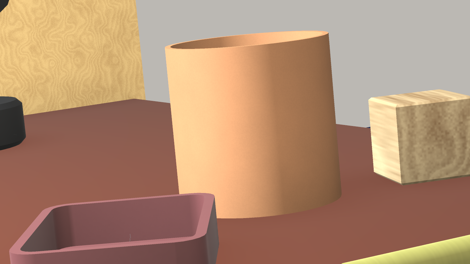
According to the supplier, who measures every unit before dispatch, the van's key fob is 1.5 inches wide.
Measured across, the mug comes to 3.4 inches.
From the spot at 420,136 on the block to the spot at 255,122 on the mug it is 4.2 inches.
